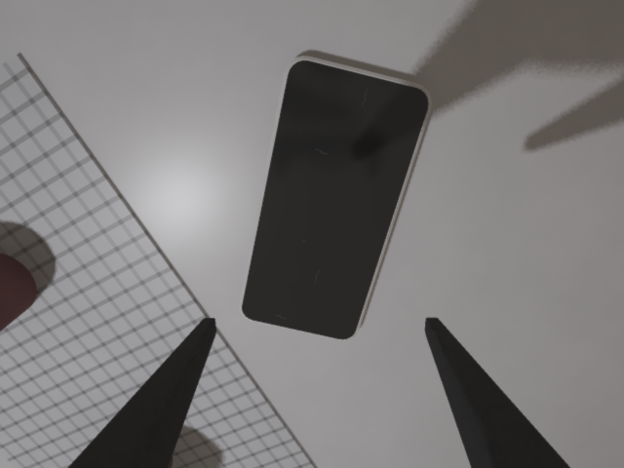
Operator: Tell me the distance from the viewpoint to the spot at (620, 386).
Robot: 28 centimetres.
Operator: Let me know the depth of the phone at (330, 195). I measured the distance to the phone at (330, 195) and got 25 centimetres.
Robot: 25 centimetres.
